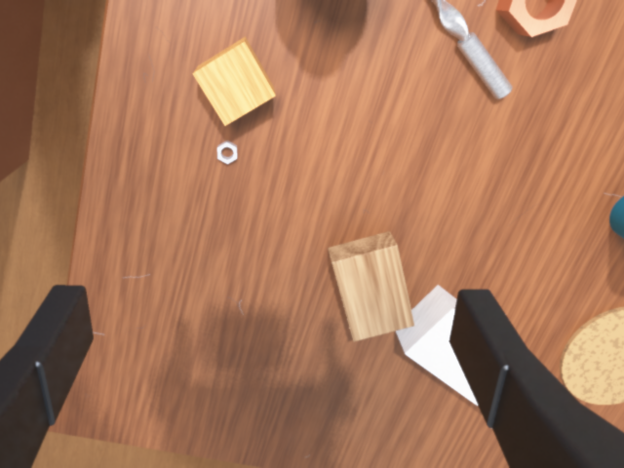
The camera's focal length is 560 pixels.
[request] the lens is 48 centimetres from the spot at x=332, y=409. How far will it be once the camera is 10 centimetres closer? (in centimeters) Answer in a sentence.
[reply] That comes to 38 centimetres.
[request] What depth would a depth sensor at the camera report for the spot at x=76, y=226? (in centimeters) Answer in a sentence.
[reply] The camera sees the spot at x=76, y=226 at a depth of 39.1 centimetres.
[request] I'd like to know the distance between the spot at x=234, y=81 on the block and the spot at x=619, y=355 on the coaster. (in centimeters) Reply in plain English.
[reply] Straight-line distance, the spot at x=234, y=81 on the block to the spot at x=619, y=355 on the coaster: 38.7 centimetres.
